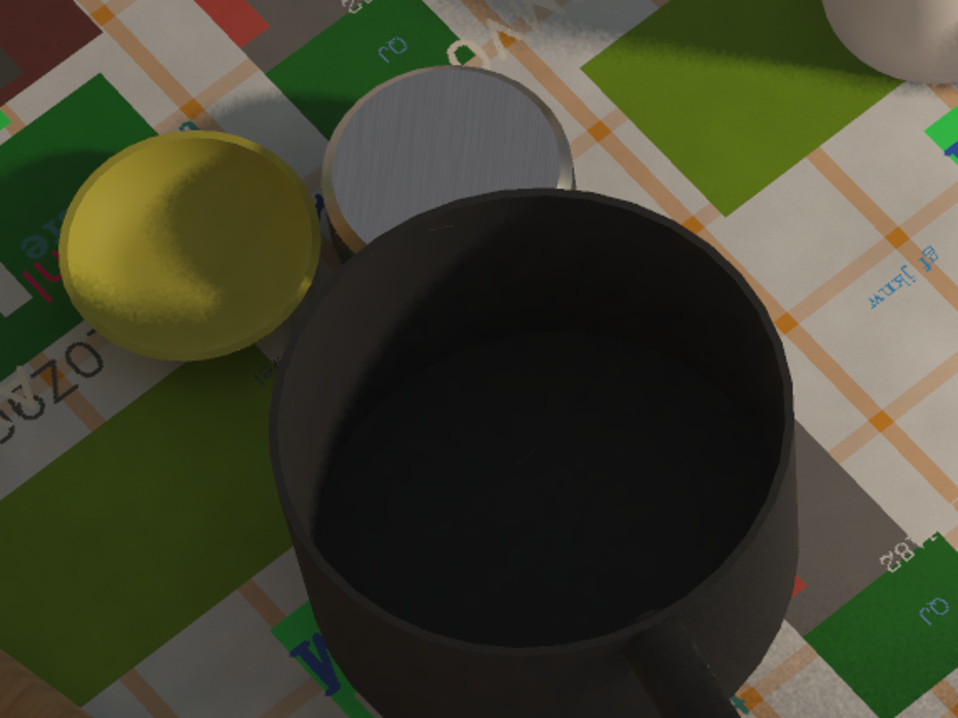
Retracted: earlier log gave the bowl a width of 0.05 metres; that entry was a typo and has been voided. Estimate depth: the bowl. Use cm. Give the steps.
True span ≈ 8.8 cm
Endpoints: (59, 246), (319, 246)
Apparent span = 319 - 59 = 260 px
Focal length ≈ 7560 px
Distance = focal length * true span / apparent span = 7560 * 8.8 / 260 = 255.9 cm
